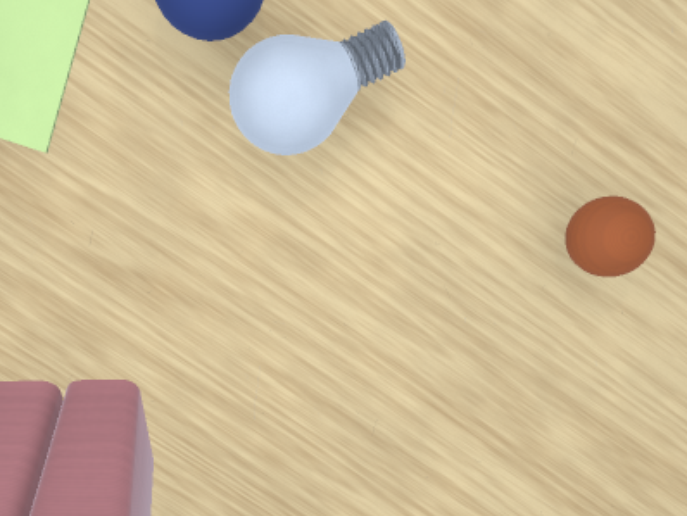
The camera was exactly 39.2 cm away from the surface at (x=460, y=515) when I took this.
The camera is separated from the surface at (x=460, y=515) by 39.2 cm.
